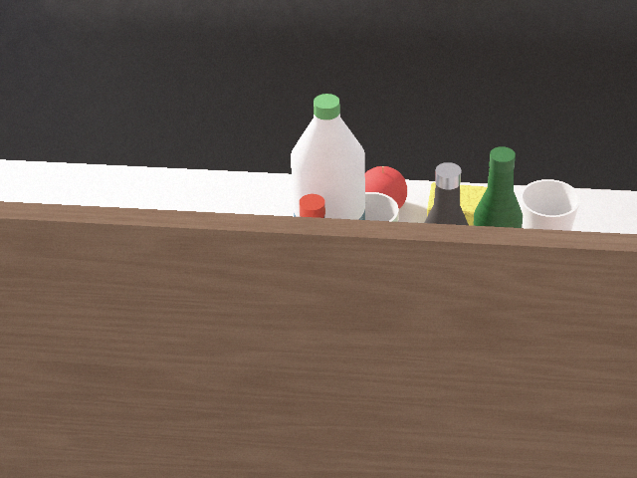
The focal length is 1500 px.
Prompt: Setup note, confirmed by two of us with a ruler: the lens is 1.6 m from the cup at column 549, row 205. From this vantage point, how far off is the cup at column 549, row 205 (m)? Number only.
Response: 1.6

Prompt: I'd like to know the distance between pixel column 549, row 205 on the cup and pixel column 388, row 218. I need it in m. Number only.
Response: 0.18

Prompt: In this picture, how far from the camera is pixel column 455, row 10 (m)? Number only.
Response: 1.83

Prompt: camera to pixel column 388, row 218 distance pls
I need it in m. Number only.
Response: 1.57

